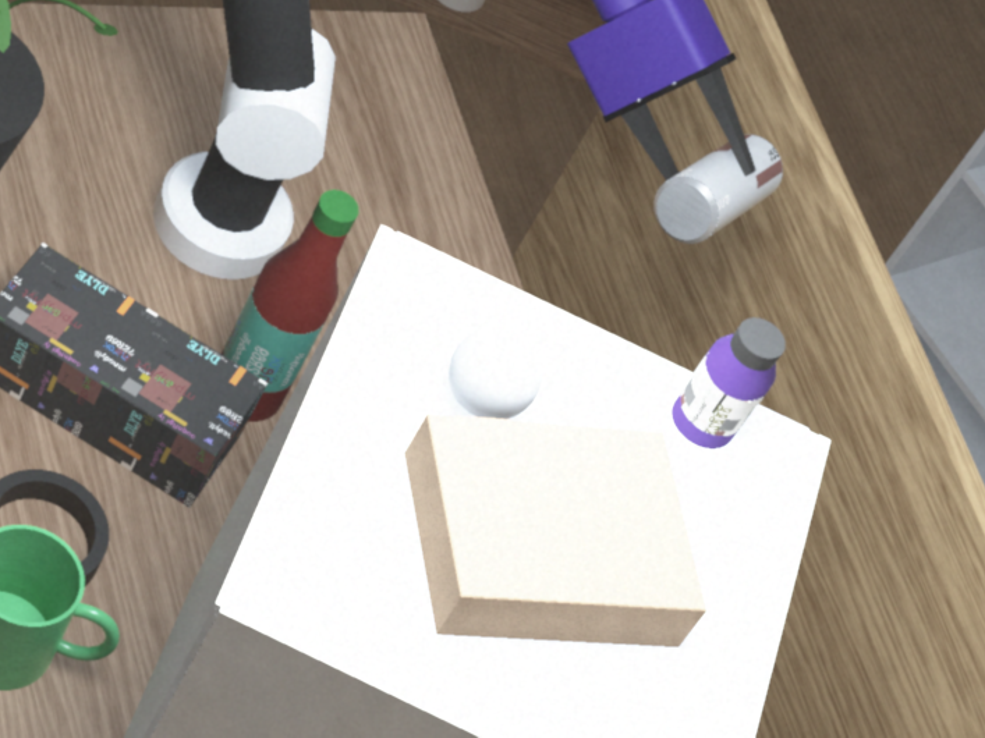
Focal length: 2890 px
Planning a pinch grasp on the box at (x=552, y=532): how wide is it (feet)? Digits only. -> 0.5
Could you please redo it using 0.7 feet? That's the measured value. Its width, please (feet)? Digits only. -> 0.7
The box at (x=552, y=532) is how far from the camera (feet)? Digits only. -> 7.2
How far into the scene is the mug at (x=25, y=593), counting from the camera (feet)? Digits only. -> 9.1
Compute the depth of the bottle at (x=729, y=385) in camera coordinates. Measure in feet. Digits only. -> 7.6
